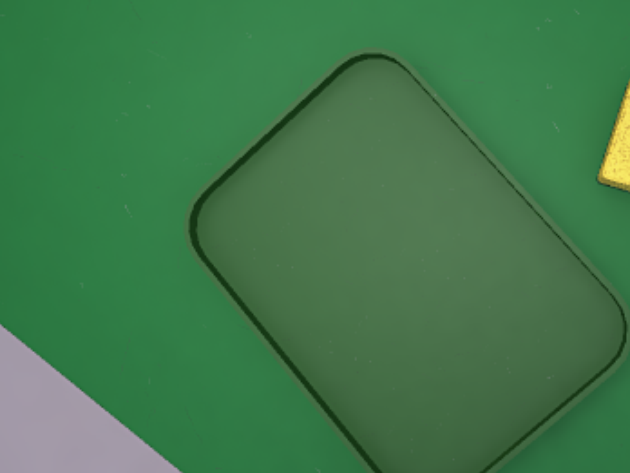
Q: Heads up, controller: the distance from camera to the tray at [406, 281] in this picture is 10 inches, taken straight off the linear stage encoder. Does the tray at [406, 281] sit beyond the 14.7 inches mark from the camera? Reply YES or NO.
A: NO.
